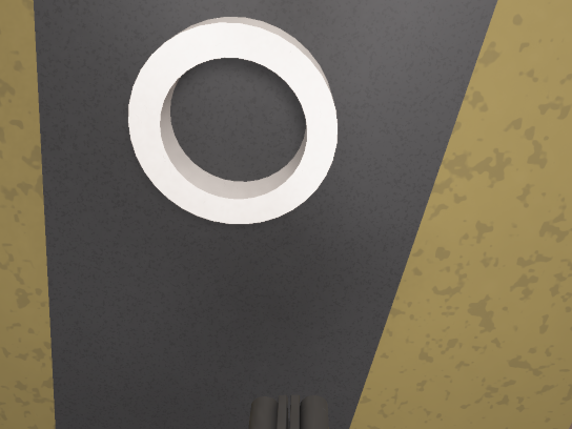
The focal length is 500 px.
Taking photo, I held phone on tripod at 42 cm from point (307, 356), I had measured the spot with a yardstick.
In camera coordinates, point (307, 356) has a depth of 42 cm.
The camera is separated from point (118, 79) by 31.8 cm.
